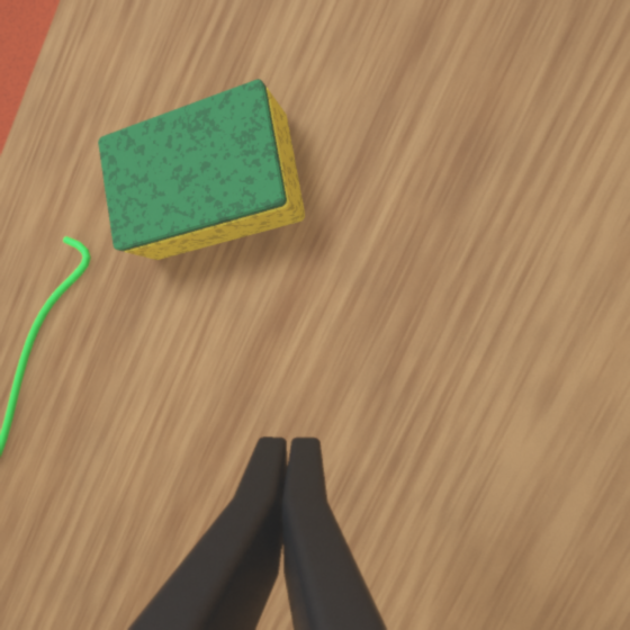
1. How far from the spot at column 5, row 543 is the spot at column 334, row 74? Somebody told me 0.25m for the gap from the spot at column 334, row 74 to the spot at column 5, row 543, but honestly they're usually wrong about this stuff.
~0.371m
